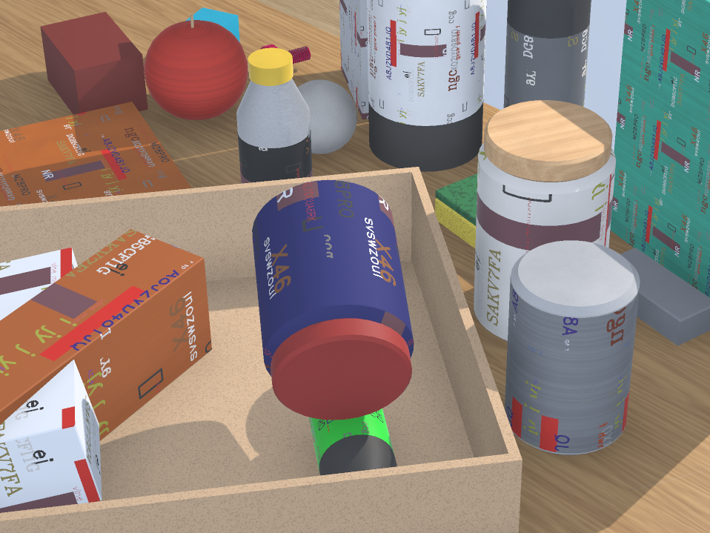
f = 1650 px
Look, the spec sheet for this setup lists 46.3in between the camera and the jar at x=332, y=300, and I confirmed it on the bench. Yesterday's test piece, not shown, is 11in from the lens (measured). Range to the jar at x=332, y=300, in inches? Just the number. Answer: 46.3
